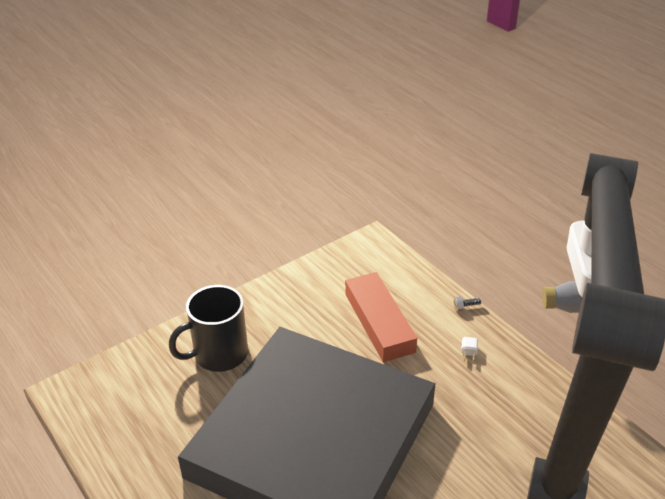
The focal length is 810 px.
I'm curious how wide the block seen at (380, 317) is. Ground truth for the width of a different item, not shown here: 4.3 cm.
Approximately 6.1 cm.

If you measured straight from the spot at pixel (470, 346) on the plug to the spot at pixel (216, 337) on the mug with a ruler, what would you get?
Approximately 36.4 cm.

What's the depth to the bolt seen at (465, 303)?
Approximately 125.8 cm.

